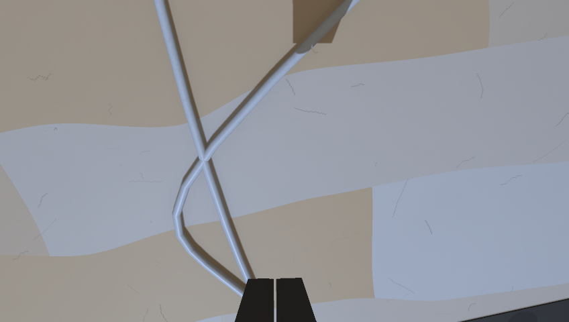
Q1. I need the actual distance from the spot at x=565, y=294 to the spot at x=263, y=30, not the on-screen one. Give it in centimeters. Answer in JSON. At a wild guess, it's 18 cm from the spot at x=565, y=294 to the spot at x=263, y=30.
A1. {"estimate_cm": 19.4}

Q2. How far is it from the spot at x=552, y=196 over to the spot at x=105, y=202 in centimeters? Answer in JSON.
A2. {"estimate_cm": 19.4}

